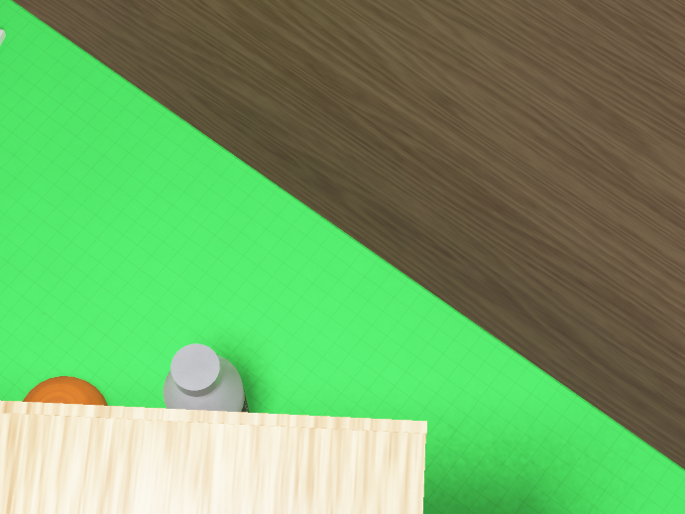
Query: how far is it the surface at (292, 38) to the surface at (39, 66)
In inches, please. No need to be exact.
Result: The direct distance between the surface at (292, 38) and the surface at (39, 66) works out to 35 inches.
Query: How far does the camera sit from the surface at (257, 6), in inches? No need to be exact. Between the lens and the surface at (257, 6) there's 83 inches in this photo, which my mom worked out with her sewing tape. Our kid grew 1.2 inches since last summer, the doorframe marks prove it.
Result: The distance from the camera to the surface at (257, 6) is 83 inches.
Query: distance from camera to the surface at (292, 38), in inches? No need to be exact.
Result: The distance from the camera to the surface at (292, 38) is 82 inches.
